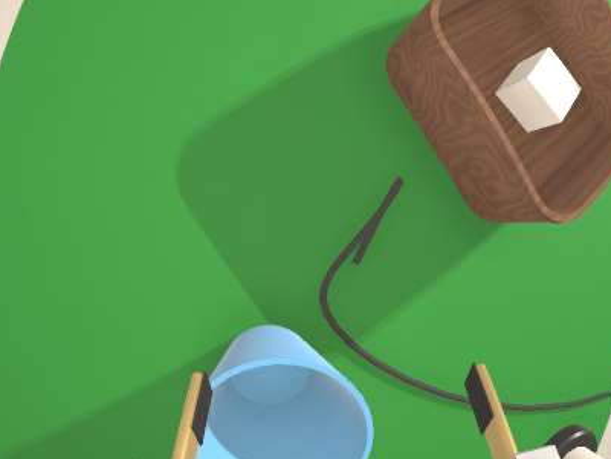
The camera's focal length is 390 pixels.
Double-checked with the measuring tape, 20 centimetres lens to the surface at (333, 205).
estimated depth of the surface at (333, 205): 20 centimetres
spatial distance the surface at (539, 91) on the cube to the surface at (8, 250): 30.7 centimetres
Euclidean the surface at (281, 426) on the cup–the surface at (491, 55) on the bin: 24.3 centimetres
